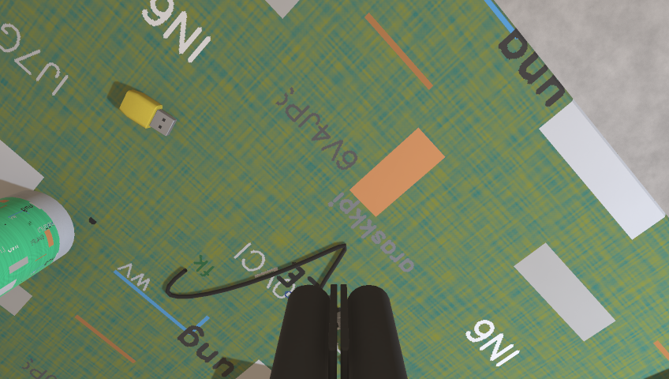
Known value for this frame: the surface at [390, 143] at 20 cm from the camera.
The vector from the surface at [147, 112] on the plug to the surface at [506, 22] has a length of 17.1 cm.
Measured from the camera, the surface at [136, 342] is 24.4 cm away.
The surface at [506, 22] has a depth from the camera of 18.1 cm.
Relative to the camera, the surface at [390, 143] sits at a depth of 20 cm.
